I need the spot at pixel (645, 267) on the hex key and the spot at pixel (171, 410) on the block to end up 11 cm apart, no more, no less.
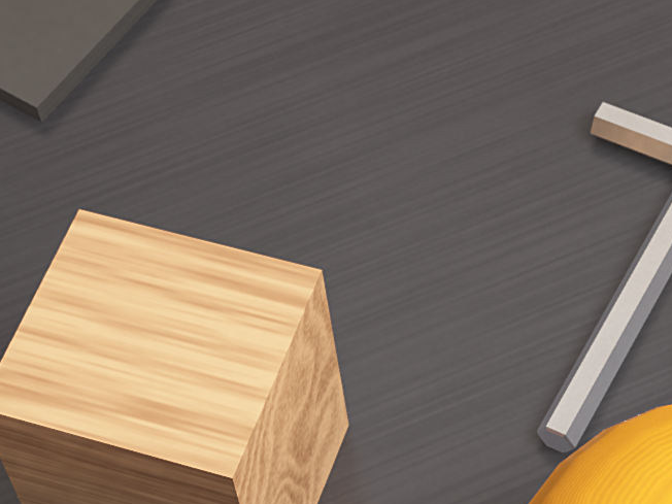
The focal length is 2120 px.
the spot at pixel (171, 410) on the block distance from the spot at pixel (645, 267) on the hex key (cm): 10.5
